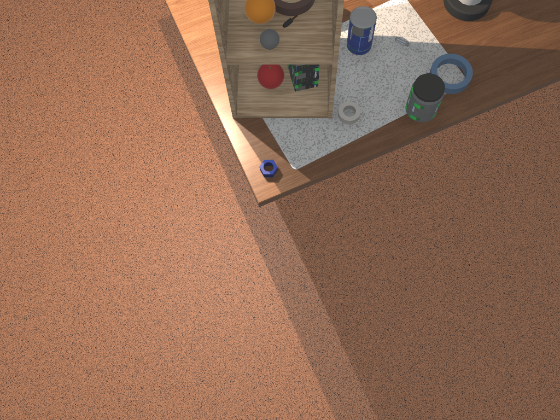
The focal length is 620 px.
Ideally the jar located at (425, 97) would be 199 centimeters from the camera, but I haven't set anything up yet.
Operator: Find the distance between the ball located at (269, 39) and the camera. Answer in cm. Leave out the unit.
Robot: 131
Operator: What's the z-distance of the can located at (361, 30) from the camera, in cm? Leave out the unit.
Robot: 152
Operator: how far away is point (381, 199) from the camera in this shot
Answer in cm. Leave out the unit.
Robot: 245
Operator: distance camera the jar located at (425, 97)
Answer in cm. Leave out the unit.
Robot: 145
